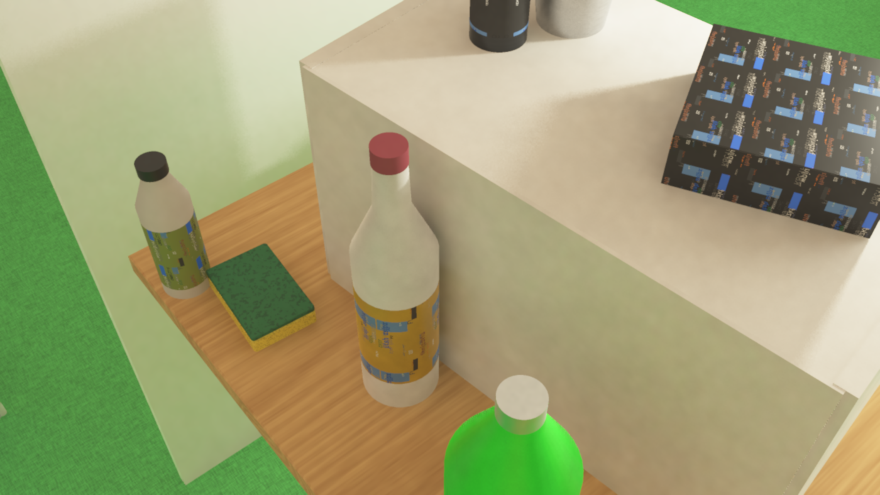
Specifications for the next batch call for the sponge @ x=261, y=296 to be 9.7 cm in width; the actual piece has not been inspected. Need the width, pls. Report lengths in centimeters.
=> About 7.6 centimetres
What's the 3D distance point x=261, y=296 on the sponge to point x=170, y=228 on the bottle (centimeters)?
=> About 11.6 centimetres
